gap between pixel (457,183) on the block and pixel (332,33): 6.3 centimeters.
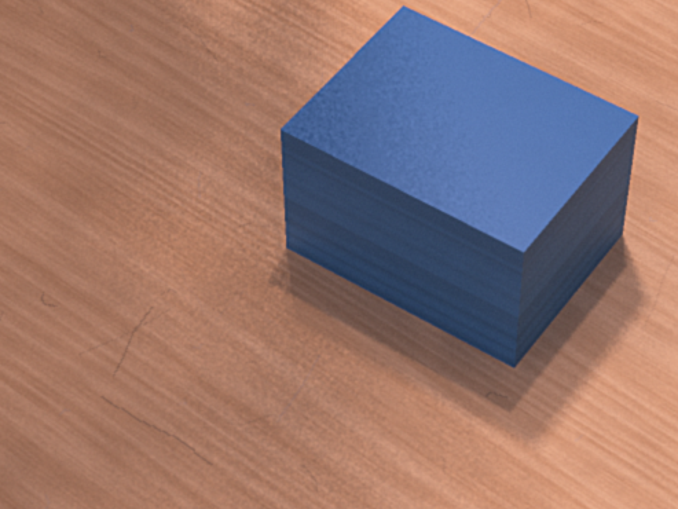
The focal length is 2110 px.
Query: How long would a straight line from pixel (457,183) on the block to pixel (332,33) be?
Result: 6.3 centimeters
